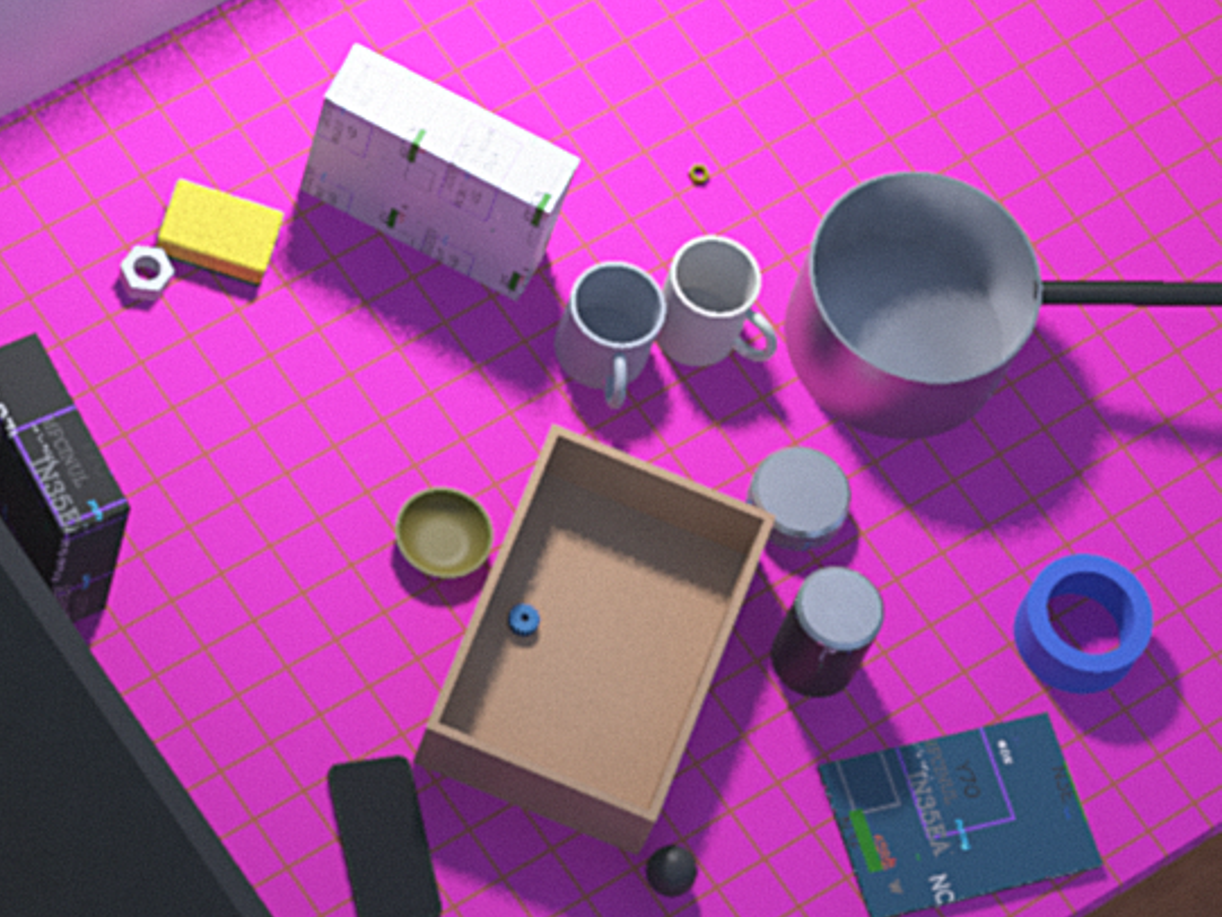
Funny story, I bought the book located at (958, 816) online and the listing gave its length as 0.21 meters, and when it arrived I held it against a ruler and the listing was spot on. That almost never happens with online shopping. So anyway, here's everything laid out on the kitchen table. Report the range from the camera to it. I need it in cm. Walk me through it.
Physical size = 21.0 cm (given)
Edge pixels: (842, 844), (1075, 788)
Apparent size = √((1075 - 842)² + (844 - 788)²) = 240 px
Focal length ≈ 5640 px
Distance from the camera = focal length × physical size / apparent size = 5640 × 21.0 / 240 = 493.5 cm
